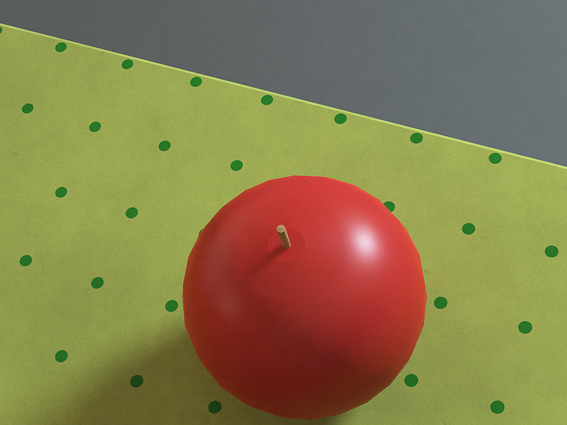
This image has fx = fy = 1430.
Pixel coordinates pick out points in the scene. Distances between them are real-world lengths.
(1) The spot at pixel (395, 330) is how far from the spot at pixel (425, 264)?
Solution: Around 2.6 in
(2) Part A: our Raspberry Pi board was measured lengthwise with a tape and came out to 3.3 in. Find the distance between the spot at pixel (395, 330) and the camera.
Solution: Around 16.4 in
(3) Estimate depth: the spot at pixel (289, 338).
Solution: Around 16 in
